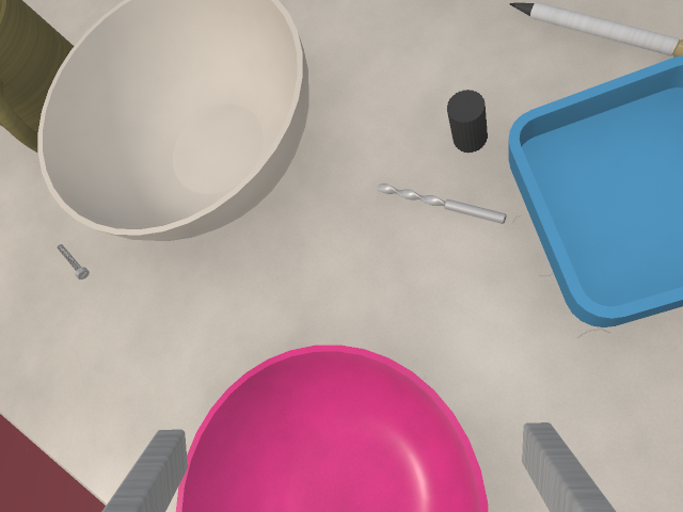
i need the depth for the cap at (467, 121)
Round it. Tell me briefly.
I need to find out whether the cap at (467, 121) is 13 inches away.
It's about 11 inches away.
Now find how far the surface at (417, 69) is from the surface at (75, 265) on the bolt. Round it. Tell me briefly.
Straight line: 10 inches.
